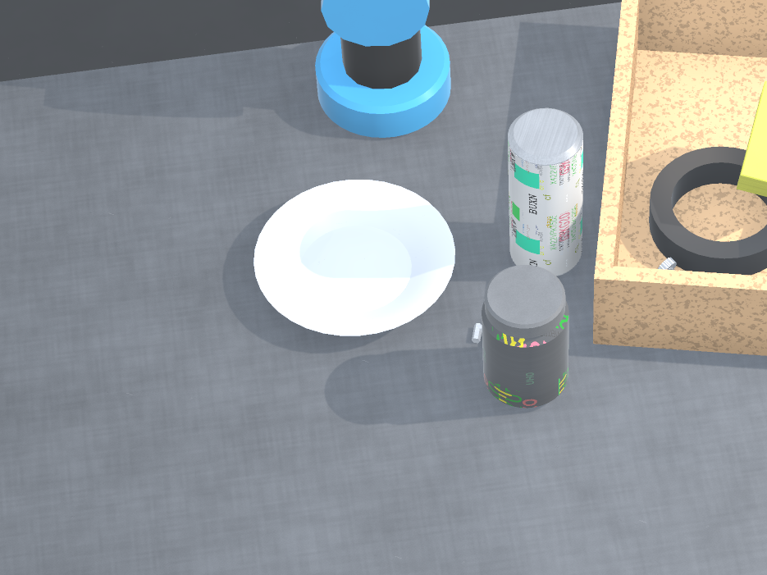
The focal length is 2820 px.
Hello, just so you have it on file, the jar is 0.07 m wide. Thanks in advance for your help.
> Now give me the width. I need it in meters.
0.07 m
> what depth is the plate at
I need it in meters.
2.47 m
